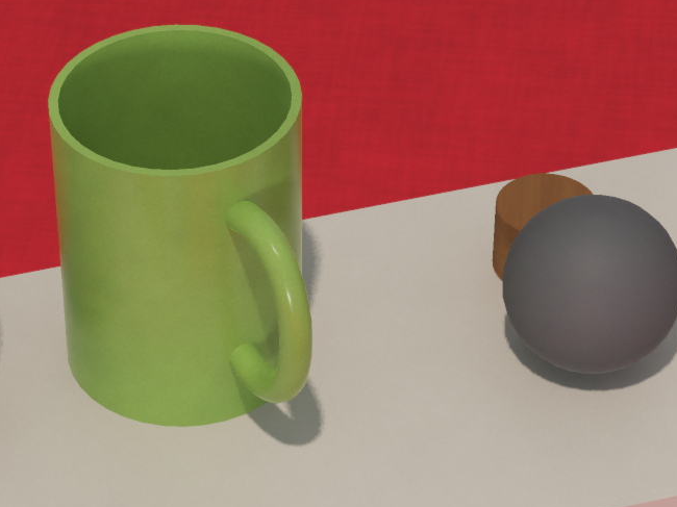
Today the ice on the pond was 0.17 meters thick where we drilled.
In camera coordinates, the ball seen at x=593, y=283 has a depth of 0.85 meters.
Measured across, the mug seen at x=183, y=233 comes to 0.08 meters.
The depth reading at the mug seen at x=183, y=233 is 0.83 meters.
